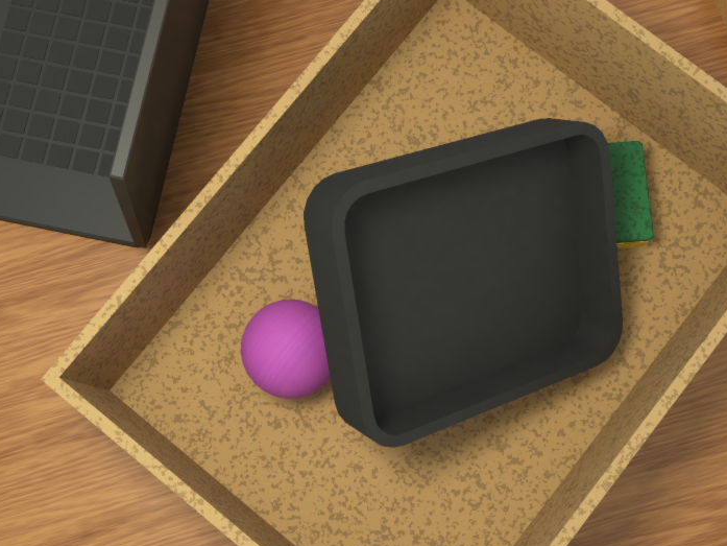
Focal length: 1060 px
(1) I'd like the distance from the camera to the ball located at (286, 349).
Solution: 68 centimetres.
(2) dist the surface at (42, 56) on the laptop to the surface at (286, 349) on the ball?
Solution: 29.5 centimetres.
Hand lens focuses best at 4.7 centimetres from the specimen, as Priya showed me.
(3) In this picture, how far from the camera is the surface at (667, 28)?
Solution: 78.5 centimetres.
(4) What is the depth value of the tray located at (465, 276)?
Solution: 68 centimetres.
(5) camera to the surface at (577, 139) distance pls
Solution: 68.4 centimetres.
